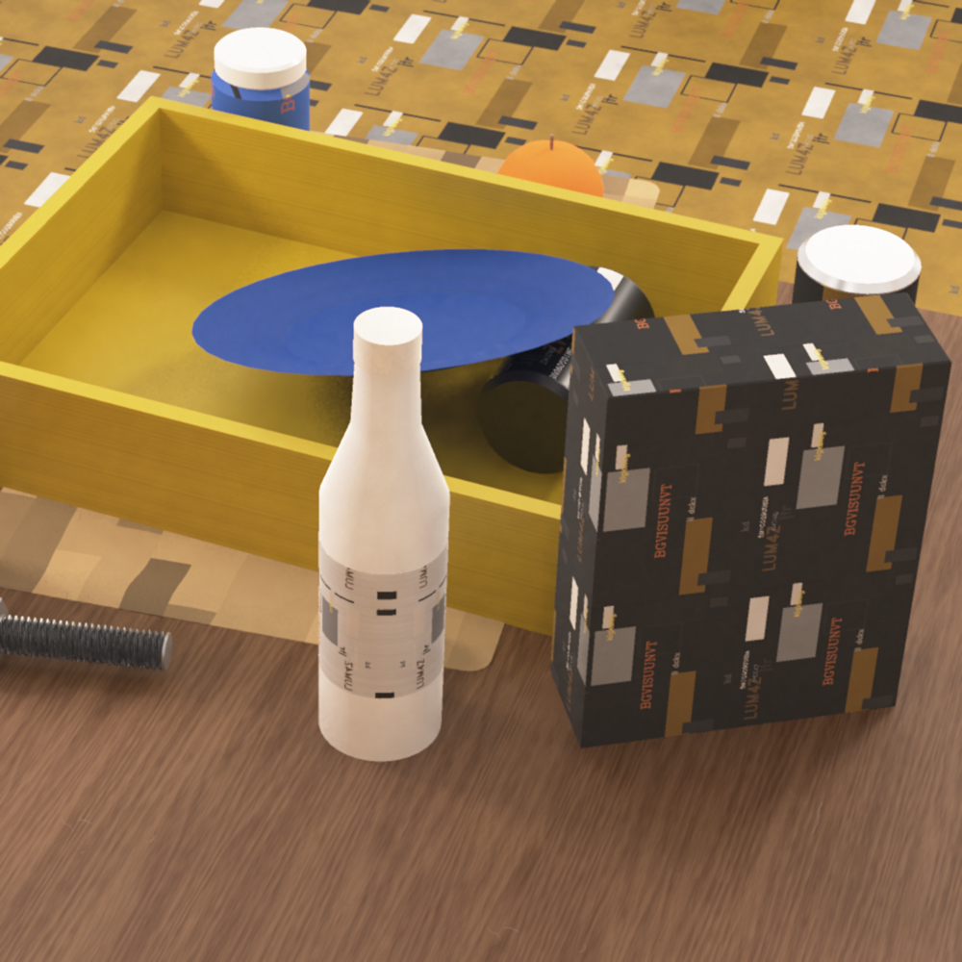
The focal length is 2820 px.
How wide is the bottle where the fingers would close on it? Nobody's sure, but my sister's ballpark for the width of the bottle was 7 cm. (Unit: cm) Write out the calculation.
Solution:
Distance ≈ 129.5 cm
Edges: (320, 533), (448, 534)
Apparent size = √((448 - 320)² + (534 - 533)²) = 128 px
True size = distance · apparent size / focal length = 129.5 · 128 / 2820 = 5.9 cm
